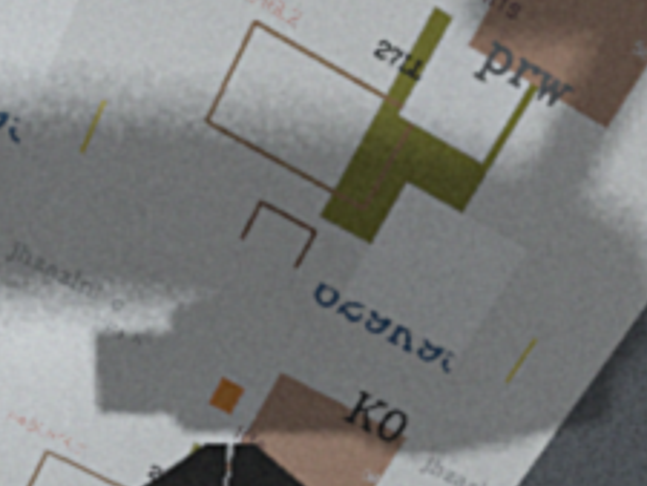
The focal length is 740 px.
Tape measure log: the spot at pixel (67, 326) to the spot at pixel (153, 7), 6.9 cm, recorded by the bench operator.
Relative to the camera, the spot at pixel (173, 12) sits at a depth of 15.4 cm.
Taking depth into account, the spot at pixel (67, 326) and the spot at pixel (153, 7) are 6.9 cm apart.
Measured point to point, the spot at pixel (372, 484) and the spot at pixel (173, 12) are 11.1 cm apart.
